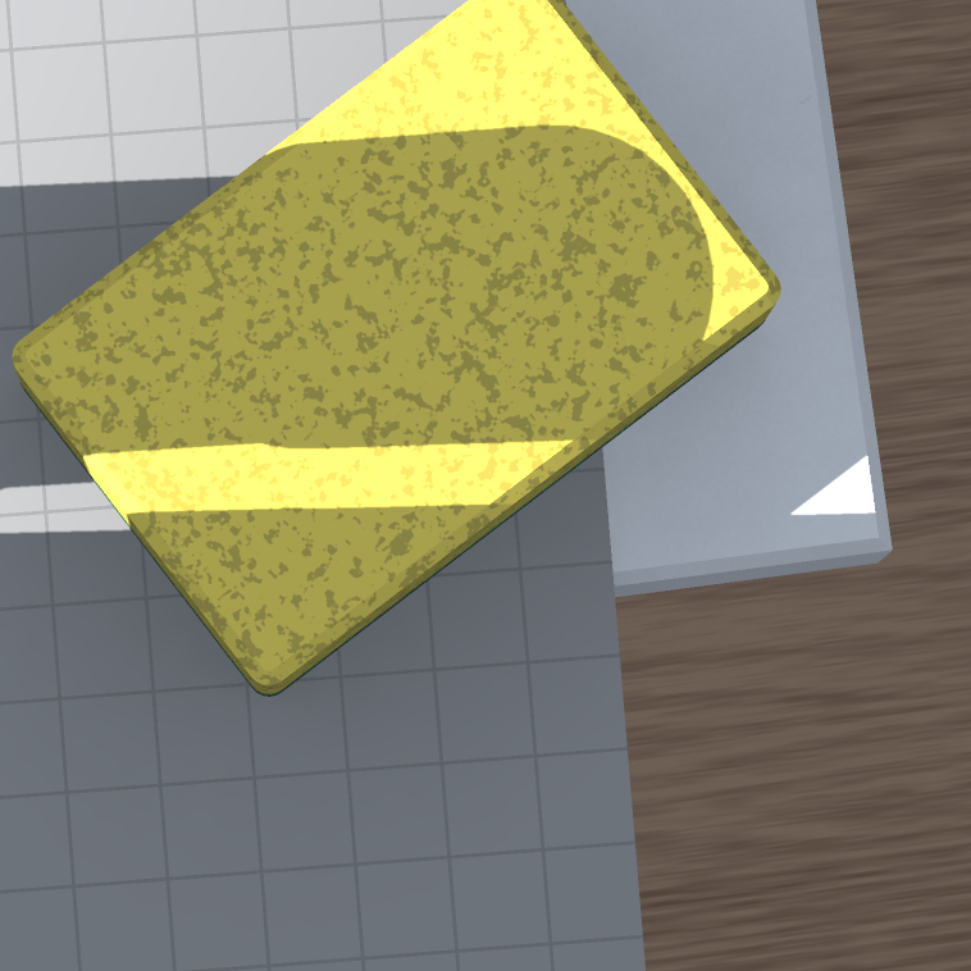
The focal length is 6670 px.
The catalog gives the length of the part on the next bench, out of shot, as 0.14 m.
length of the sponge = 0.1 m
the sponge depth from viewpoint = 0.97 m
